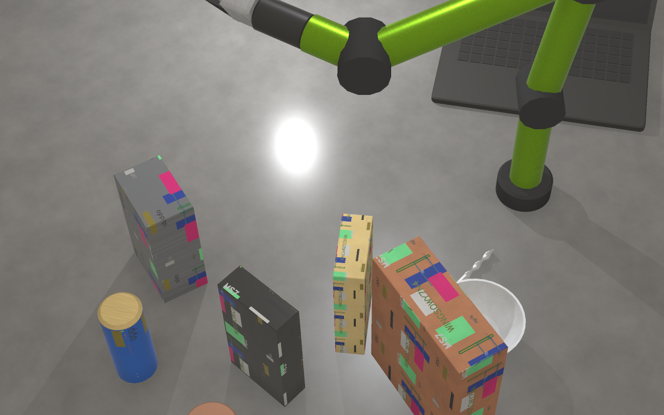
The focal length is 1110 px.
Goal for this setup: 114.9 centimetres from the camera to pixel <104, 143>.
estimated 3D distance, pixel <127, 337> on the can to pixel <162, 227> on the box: 14.1 centimetres.
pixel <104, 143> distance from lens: 165 centimetres.
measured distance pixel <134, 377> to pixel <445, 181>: 52.2 centimetres.
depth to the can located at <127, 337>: 131 centimetres.
